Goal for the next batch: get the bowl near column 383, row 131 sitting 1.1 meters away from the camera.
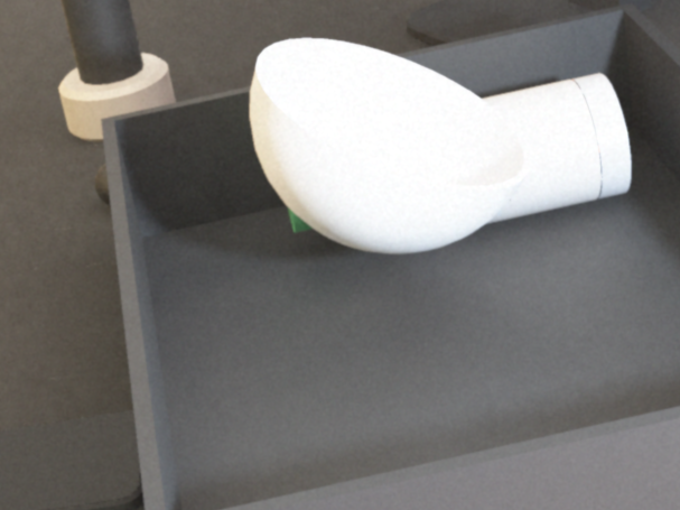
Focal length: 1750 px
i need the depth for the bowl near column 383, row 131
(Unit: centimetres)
88.5
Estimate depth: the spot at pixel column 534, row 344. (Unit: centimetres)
80.9
